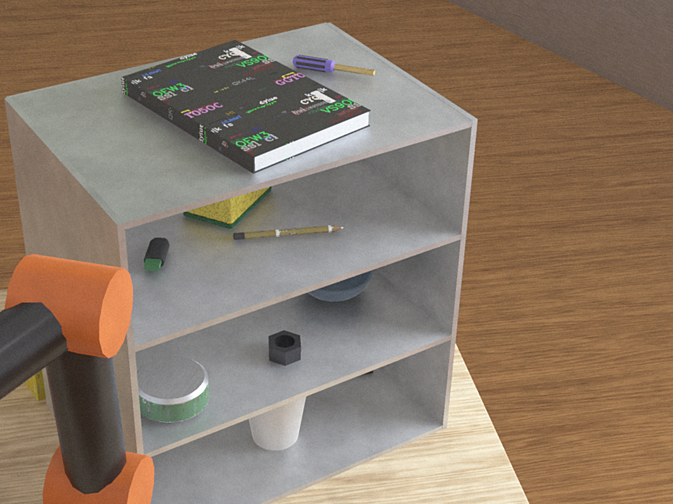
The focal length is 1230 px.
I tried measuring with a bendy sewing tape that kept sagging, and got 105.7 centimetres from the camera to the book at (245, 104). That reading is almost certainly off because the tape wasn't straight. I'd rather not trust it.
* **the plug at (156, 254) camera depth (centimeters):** 137.6
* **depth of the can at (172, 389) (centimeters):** 138.2
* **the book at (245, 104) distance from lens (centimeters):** 134.5
